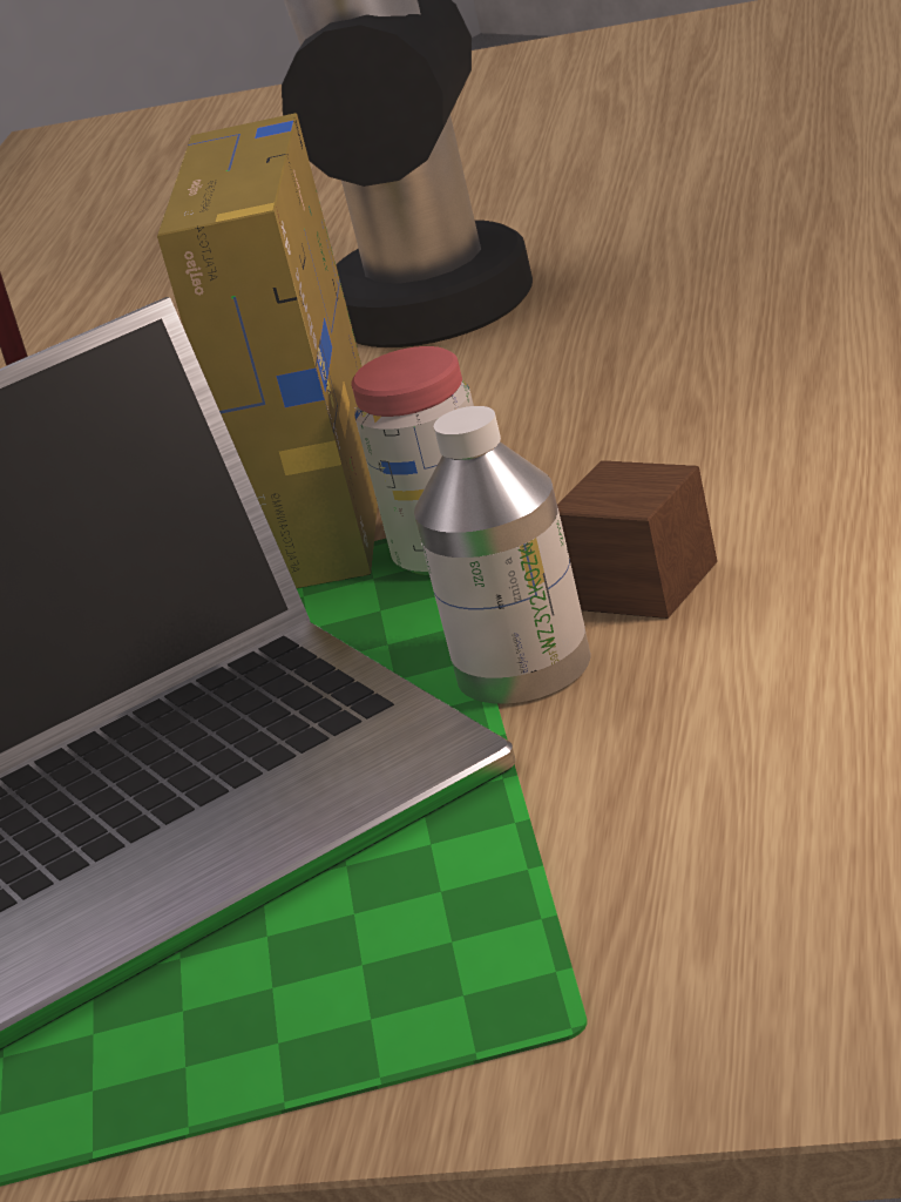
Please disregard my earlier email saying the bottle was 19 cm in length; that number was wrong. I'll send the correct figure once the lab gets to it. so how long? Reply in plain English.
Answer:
The longest visible dimension of the bottle is 15 cm.
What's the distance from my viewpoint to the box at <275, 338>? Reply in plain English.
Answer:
The box at <275, 338> is at a depth of 136 cm.
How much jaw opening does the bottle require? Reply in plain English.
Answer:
Measured across, the bottle comes to 7 cm.
